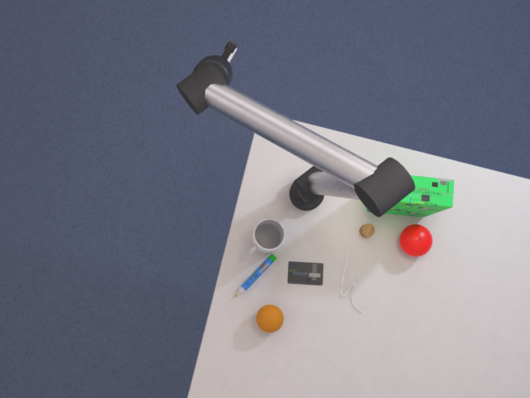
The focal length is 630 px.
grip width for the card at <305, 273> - 0.05 m
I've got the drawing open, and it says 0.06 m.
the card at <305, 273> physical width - 0.06 m
